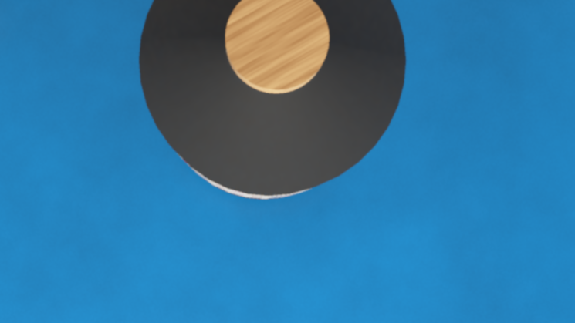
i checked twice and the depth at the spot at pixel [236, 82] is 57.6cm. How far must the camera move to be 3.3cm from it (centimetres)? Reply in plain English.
Going by the figure you gave, it's 54.3cm.

